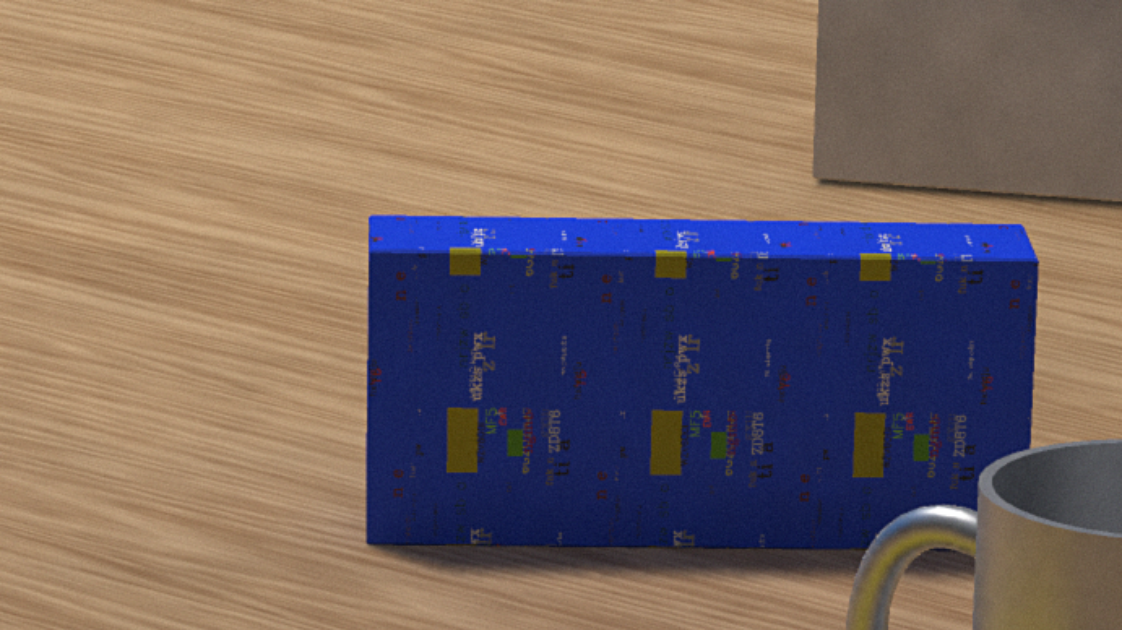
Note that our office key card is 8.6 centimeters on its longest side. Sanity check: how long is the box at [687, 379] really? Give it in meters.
0.18 meters

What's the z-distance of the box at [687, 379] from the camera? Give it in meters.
1.65 meters

